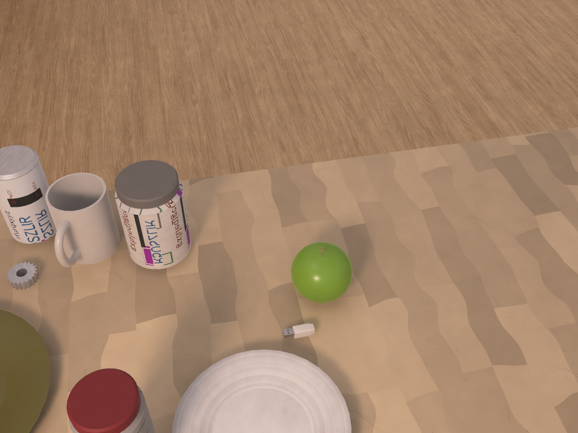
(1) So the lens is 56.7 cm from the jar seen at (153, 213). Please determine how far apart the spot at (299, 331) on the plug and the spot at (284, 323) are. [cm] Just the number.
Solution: 2.2
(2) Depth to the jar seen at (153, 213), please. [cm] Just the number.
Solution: 56.7
